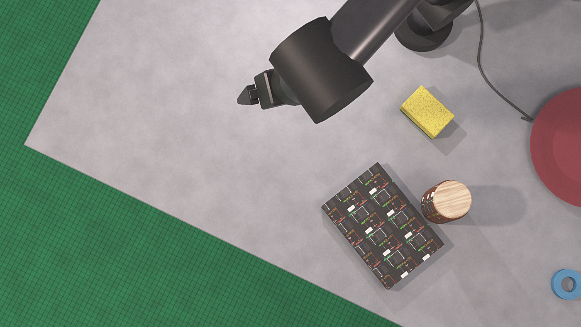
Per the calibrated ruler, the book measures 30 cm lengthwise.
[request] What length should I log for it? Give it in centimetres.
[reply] 30 cm.
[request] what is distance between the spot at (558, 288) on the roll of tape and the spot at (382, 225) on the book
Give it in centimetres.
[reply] 53 cm.
